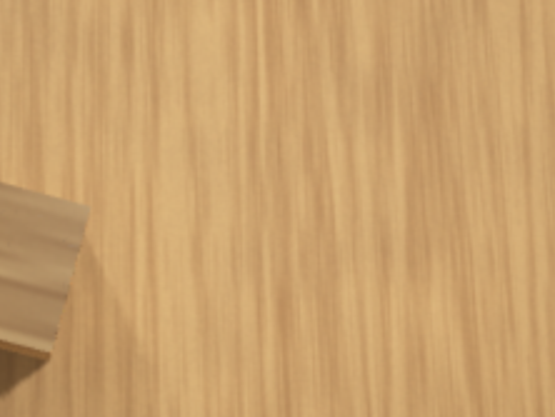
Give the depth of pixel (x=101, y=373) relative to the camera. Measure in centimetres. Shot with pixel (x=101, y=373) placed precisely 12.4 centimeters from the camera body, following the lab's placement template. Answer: The range from the camera to pixel (x=101, y=373) is 12.4 centimeters.
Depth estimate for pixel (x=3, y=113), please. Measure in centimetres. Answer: Seen from the camera, pixel (x=3, y=113) lies at a depth of 12.8 centimeters.
